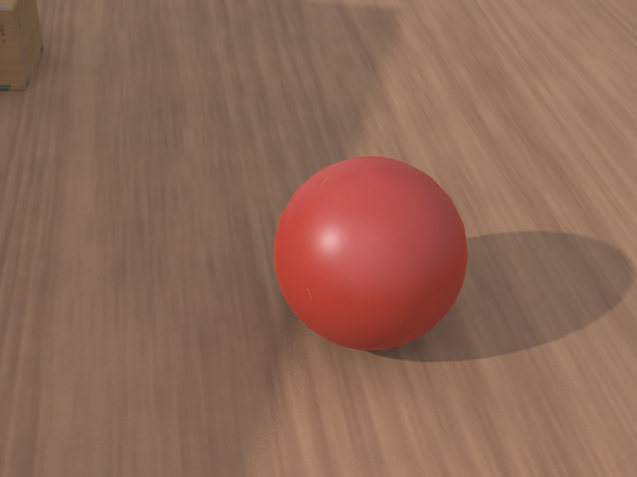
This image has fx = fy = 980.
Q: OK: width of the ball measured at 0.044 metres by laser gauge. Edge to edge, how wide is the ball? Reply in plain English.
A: In reality, the ball is 0.044 metres wide.
